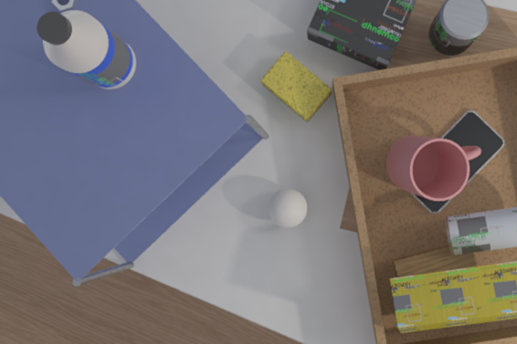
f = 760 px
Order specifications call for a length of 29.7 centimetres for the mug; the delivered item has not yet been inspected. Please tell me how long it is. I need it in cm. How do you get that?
Depth ≈ 104.0 cm
Edges: (387, 157), (467, 176)
Size in the image = sqrt((467 - 387)^2 + (176 - 157)^2) = 82 px
Real size = depth * size in the image / focal length = 104.0 * 82 / 760 = 11.2 cm
